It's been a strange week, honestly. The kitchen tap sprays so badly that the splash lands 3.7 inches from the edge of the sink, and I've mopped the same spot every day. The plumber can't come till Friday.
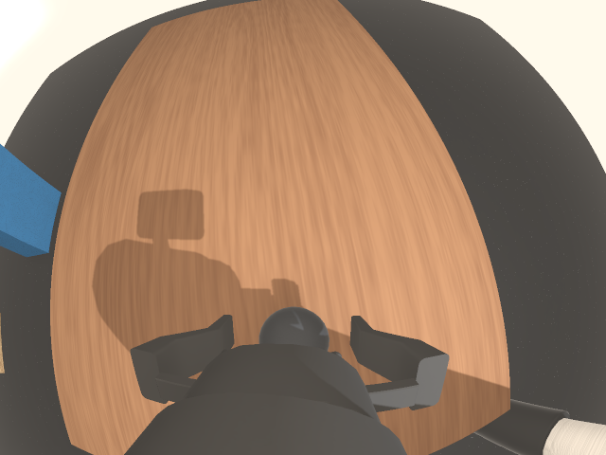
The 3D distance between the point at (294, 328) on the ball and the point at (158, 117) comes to 14.4 inches.
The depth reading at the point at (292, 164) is 10.9 inches.
